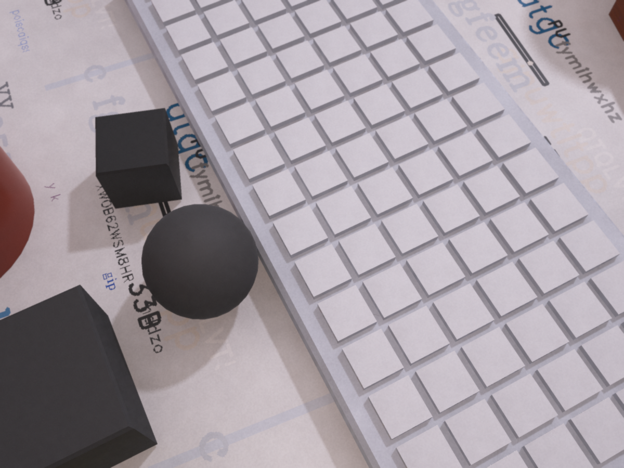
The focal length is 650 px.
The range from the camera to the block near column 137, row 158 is 25.3 cm.
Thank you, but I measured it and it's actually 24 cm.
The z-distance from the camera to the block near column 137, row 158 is 24 cm.
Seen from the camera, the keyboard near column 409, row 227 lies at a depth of 23.8 cm.
